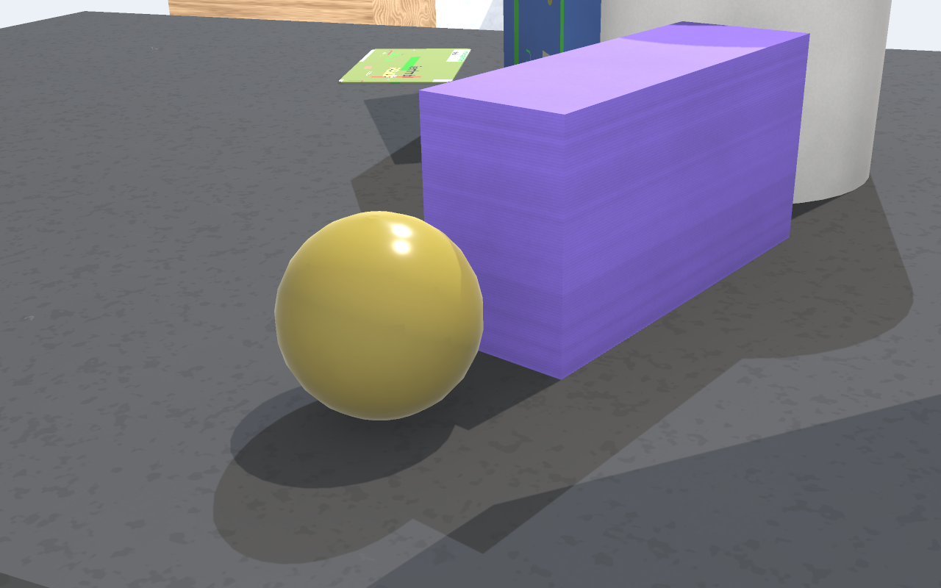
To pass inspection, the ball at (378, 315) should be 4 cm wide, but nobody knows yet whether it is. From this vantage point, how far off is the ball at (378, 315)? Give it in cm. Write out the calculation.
Real span ≈ 3.8 cm
Edges: (275, 315), (482, 315)
Span in pixels = 482 - 275 = 207 px
Focal length ≈ 1060 px
Depth = focal length × real span / span in pixels = 1060 × 3.8 / 207 = 19.5 cm
